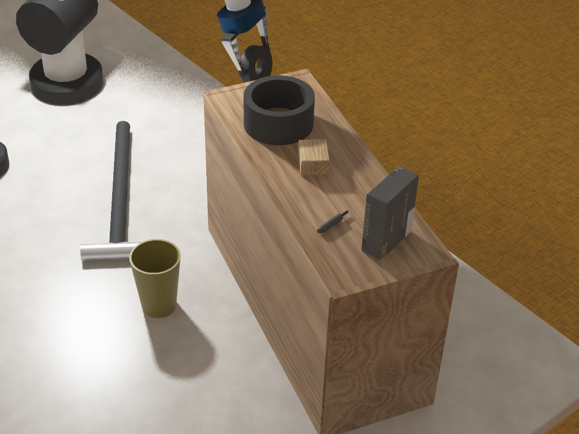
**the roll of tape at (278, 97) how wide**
0.09 metres

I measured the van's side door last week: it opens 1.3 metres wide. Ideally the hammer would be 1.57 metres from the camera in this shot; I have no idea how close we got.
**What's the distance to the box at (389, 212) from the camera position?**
1.22 metres

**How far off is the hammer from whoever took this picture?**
1.71 metres

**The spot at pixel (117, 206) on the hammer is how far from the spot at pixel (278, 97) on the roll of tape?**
0.37 metres

